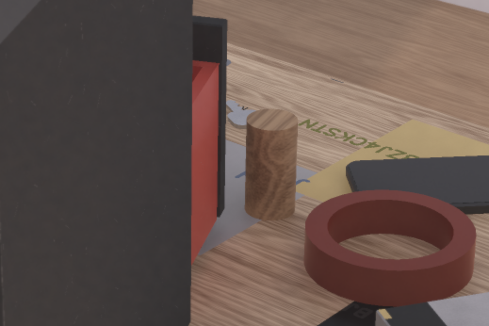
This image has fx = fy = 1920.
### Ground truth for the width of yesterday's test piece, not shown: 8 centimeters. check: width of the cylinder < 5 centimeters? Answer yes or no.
Yes

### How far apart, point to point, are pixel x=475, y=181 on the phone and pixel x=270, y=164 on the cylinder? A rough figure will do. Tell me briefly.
They're about 14 centimeters apart.

